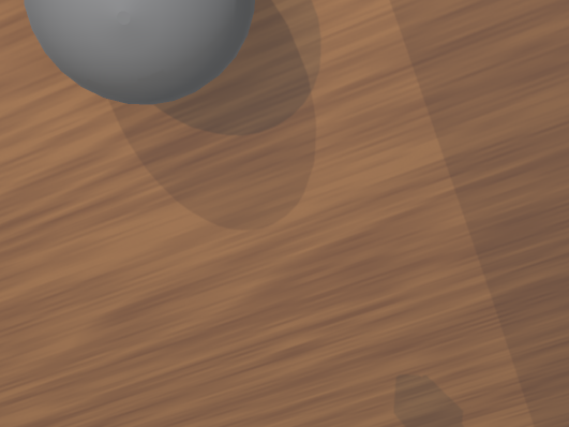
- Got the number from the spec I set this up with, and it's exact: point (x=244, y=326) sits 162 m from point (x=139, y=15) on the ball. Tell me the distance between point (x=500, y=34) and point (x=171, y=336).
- 175 mm.
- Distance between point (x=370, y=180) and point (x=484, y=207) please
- 46 mm.
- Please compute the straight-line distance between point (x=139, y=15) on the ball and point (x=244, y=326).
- About 162 mm, going by the photo. Is 162 m a typo?
